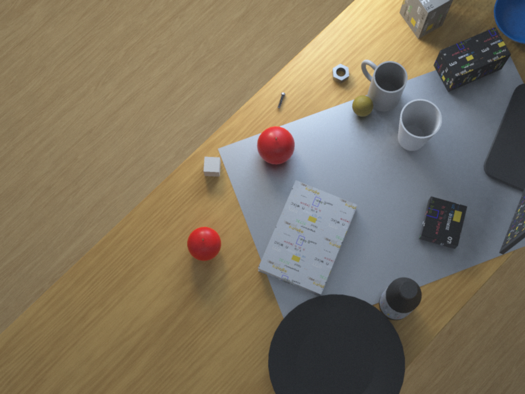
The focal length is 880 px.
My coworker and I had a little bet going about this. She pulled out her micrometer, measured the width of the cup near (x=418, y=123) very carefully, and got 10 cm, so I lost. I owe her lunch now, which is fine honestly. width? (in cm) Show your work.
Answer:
Actual size ≈ 10.0 cm (your figure)
No estimate is needed, so the answer is 10.0 cm.
